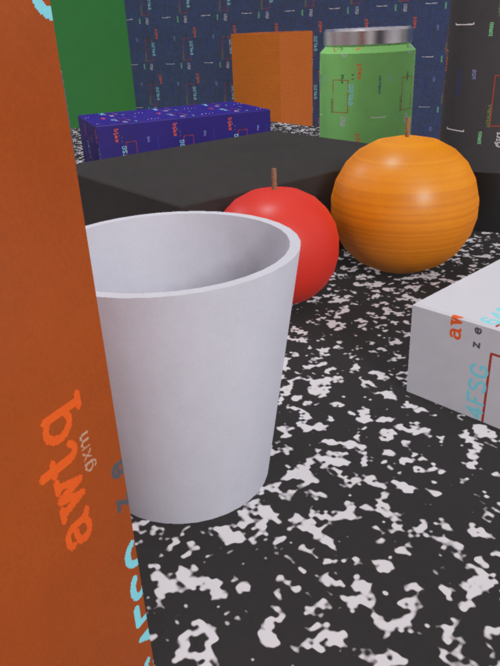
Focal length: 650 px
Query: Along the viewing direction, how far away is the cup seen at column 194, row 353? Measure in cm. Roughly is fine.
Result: 16 cm
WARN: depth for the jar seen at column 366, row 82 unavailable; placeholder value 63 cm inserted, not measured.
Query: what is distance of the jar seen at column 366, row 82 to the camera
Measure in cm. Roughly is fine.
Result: 59 cm
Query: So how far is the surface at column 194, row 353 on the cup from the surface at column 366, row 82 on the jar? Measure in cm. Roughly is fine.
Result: 50 cm
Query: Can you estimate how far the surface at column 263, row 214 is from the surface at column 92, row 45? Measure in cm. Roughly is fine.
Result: 321 cm
